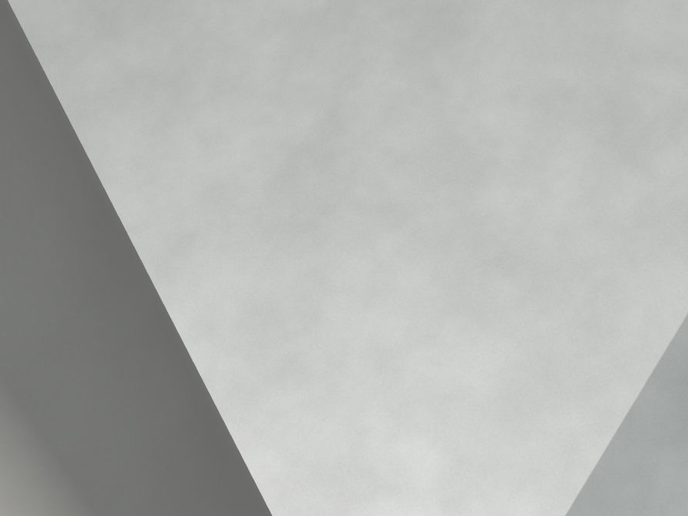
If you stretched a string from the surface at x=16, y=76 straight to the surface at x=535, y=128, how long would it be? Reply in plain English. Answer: Estimated: 58.5 centimeters.
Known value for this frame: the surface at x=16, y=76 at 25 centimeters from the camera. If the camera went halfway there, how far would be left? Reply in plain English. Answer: It works out to 12.5 centimeters.
